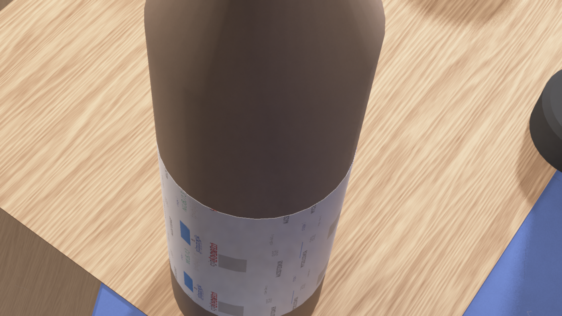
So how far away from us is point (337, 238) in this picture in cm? About 54.5 cm.
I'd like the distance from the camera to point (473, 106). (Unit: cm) About 60.1 cm.
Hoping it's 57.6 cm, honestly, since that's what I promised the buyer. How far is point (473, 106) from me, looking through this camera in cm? About 60.1 cm.
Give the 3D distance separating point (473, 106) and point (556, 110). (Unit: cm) About 5.9 cm.
